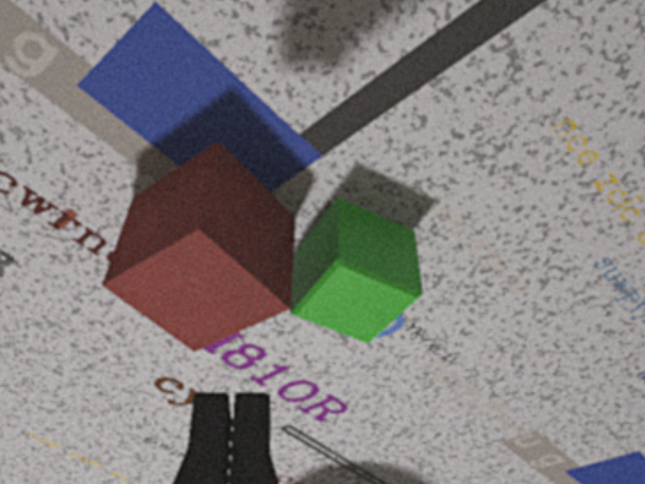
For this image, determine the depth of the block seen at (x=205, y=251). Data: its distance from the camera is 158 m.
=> That 158 m doesn't fit this picture. I'd estimate 158 millimeters.
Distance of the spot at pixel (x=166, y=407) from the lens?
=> 283 millimeters.
